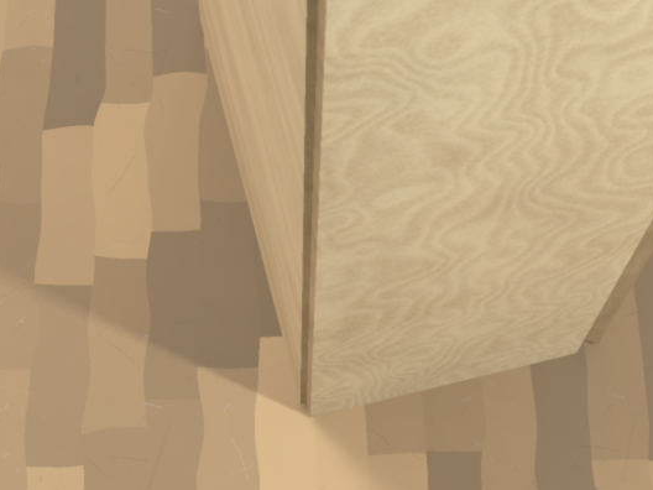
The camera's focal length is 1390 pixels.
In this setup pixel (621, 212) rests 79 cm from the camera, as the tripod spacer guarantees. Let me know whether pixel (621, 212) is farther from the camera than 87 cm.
no

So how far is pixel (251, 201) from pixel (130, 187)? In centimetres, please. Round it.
11 cm

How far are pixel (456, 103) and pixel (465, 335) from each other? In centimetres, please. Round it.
34 cm

